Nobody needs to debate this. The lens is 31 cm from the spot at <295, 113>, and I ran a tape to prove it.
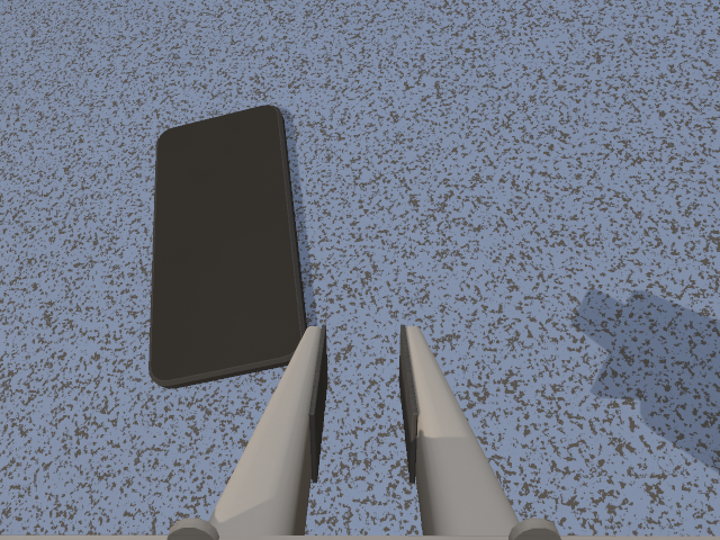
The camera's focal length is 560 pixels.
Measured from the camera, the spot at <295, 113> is 31 cm away.
